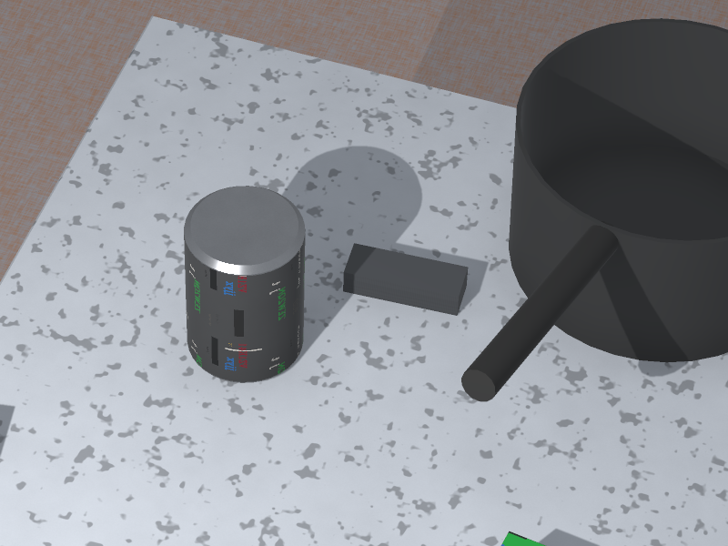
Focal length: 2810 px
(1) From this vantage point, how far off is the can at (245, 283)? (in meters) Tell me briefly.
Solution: 1.7 m from the camera.
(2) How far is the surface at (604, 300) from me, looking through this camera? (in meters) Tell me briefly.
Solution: 1.76 m, roughly.
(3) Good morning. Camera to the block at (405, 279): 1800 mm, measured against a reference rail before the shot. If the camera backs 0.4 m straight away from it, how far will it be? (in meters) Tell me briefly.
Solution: It works out to 2.2 m.
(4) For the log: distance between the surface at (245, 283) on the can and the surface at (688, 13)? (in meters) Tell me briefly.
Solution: Straight line: 1.74 m.
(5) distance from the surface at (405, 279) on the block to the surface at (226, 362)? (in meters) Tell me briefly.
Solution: 0.13 m
